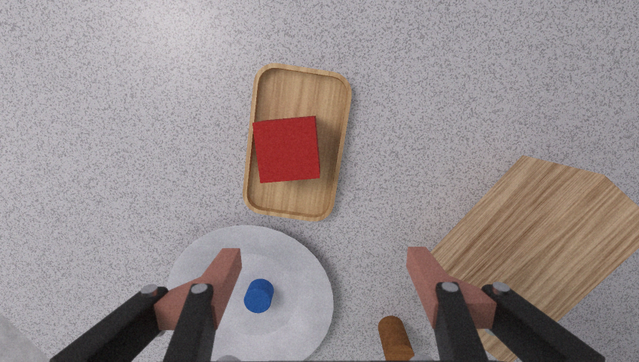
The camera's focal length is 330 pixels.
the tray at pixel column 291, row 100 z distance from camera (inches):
12.3
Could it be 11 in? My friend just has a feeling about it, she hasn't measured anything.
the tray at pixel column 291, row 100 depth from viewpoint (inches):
12.3
